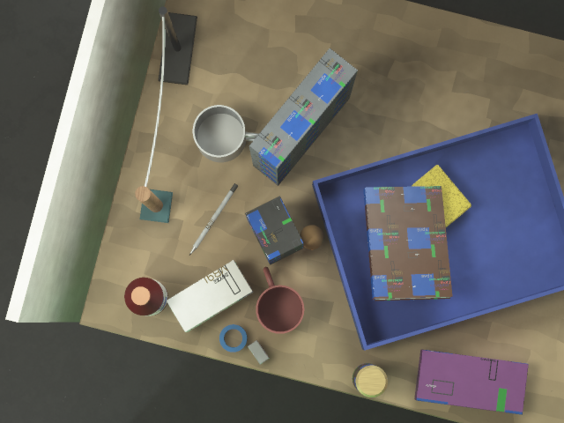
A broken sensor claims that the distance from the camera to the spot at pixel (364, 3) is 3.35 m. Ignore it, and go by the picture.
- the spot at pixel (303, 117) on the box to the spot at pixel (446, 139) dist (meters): 0.39
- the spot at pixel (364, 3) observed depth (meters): 2.65
